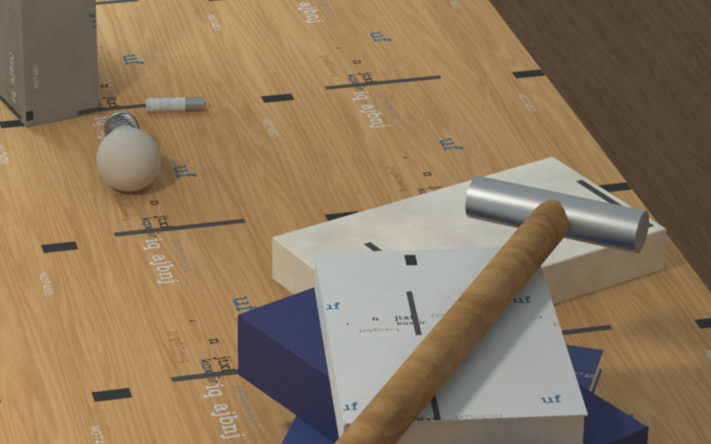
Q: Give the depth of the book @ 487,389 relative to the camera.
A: 1.57 m
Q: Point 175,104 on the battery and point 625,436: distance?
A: 0.66 m
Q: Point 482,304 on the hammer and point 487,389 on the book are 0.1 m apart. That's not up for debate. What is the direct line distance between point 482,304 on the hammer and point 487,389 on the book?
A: 0.1 m
